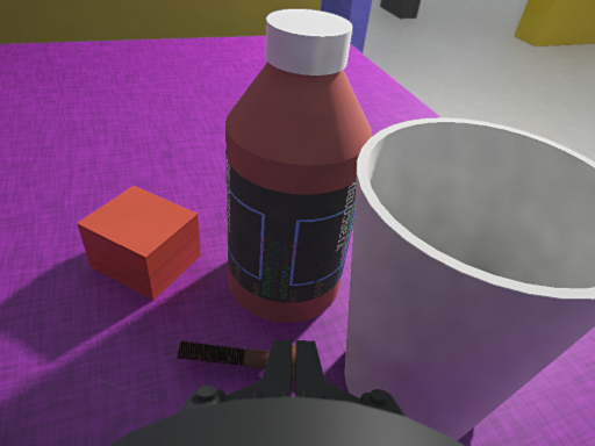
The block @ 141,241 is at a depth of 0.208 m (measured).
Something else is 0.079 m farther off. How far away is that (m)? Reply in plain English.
It works out to 0.287 m.
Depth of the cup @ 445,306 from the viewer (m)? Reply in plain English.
0.112 m.
